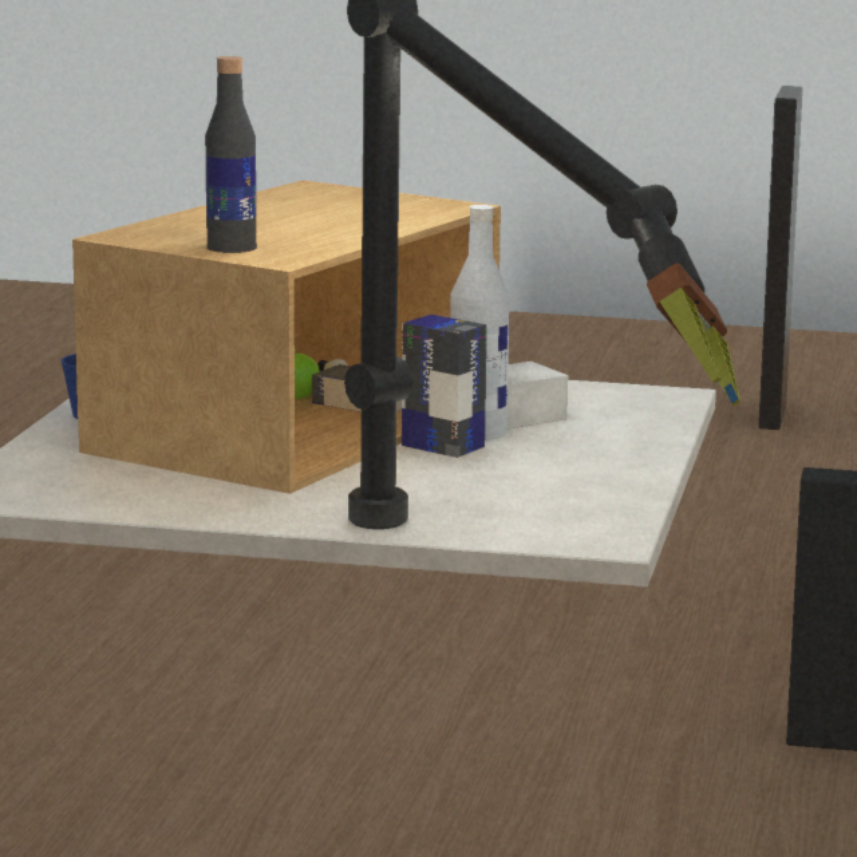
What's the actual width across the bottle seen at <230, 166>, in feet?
Around 0.2 feet, I'd say.

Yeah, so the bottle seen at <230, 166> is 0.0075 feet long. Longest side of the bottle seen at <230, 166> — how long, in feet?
Roughly 0.8 feet. The 0.0075 feet figure must have the wrong number or unit.

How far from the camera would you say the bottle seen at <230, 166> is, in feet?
Depth: 9.5 feet.

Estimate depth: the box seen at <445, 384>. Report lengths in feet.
It's about 10 feet away.

